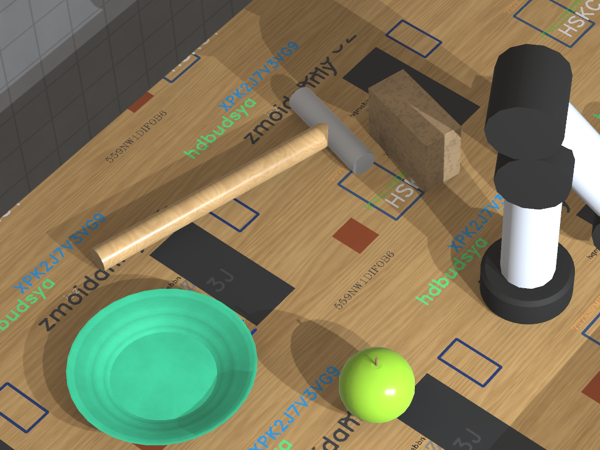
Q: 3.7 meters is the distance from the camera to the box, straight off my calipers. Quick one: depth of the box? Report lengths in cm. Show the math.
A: Distance ≈ 370.0 cm (as stated)
So the depth is 370.0 cm.
